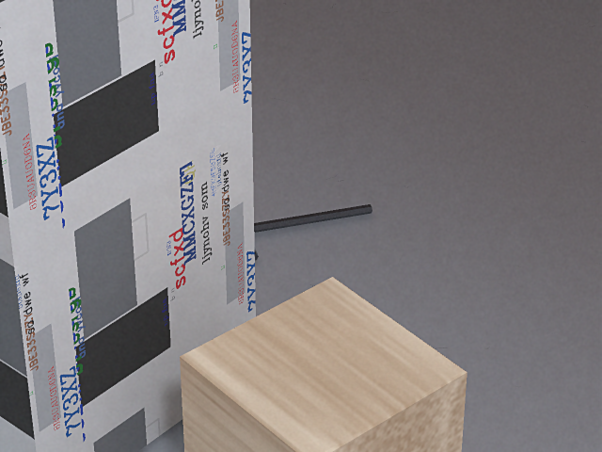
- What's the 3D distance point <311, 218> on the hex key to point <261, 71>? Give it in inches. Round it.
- about 4 inches
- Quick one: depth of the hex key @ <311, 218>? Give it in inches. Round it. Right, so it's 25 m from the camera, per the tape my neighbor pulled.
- It looks closer to 25 inches, so I'd double-check that 25 m.
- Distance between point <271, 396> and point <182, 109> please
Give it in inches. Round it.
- about 3 inches
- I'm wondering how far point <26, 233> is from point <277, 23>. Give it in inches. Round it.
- about 12 inches
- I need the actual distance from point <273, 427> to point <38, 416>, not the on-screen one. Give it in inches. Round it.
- about 3 inches
